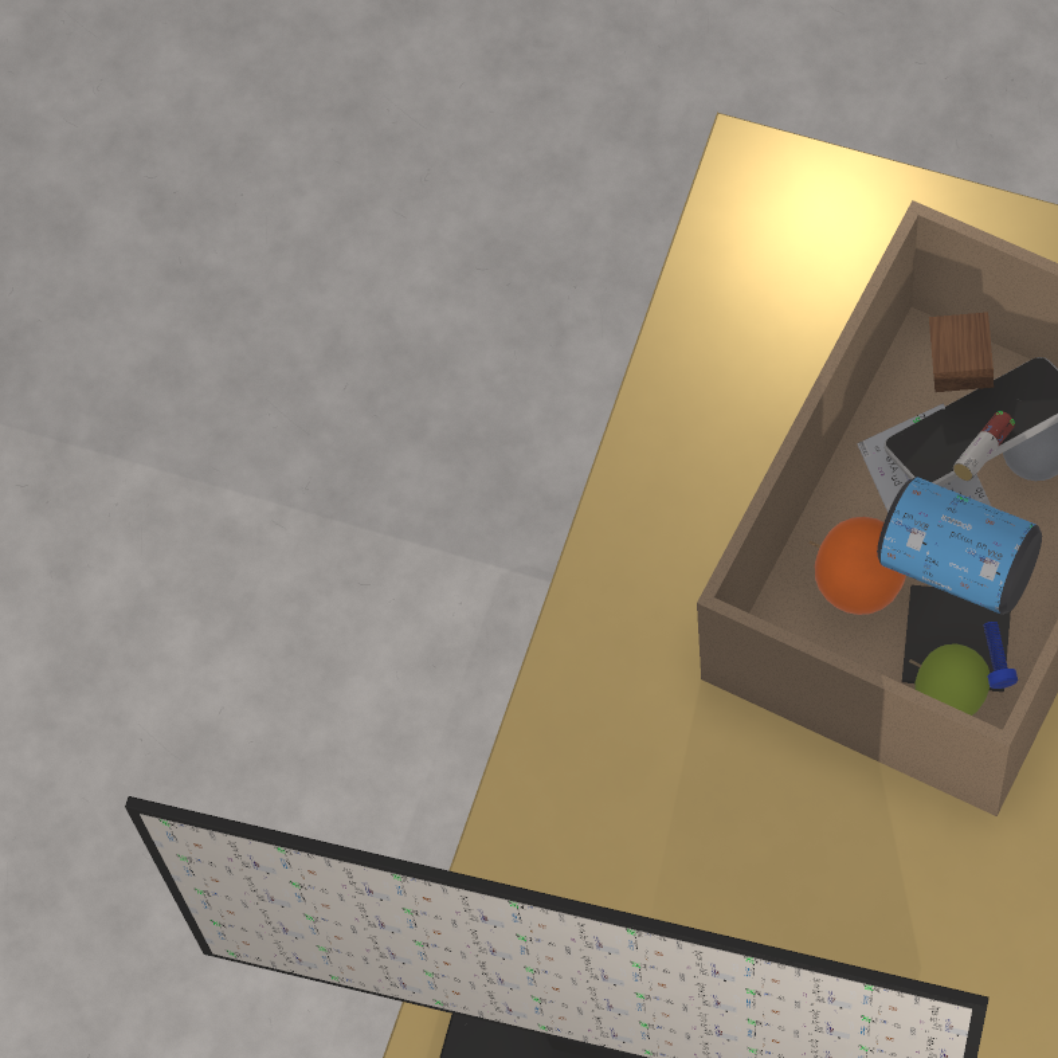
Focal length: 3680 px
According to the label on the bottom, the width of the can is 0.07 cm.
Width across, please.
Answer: 0.07 cm can't be right. It looks like about 0.07 meters.
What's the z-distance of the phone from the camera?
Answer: 2.92 meters
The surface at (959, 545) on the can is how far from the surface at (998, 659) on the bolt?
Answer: 0.12 meters
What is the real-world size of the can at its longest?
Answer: 0.12 meters
